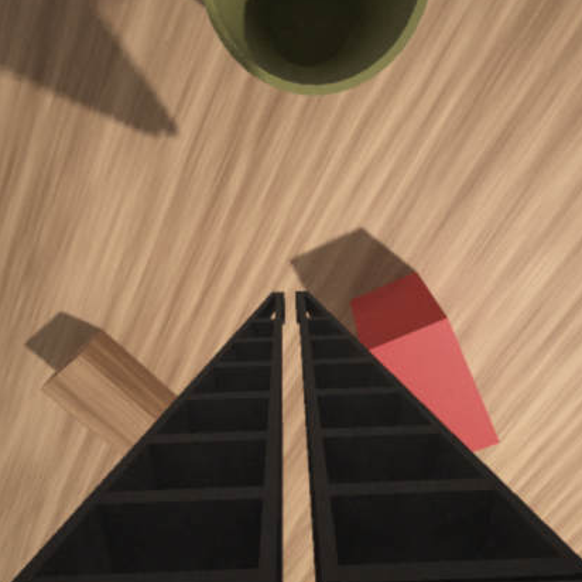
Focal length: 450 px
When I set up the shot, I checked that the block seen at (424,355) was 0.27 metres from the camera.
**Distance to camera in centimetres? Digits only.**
27

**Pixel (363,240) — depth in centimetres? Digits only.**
31.6

